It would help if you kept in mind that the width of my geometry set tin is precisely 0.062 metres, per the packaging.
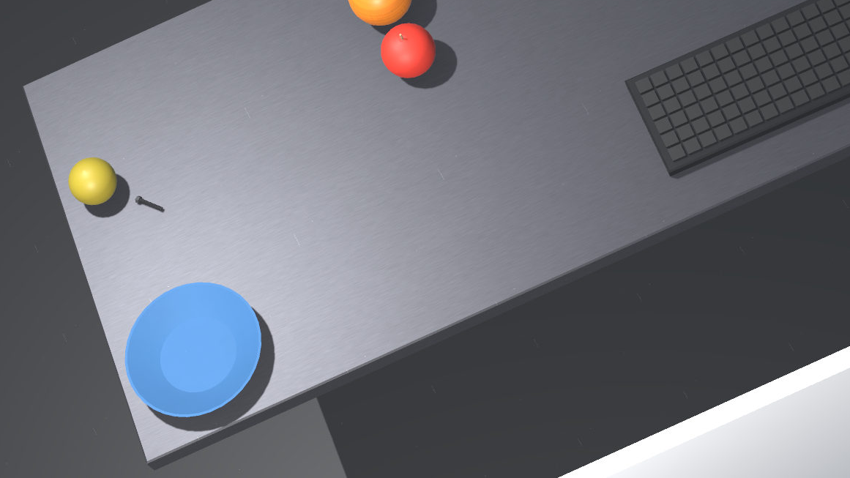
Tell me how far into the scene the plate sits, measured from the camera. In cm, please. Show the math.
True size ≈ 16.1 cm
Edges: (142, 400), (243, 299)
Size in the image = √((243 − 142)² + (400 − 299)²) = 143 px
Focal length ≈ 2050 px
Distance = focal length × true size ÷ size in the image = 2050 × 16.1 ÷ 143 = 230.8 cm
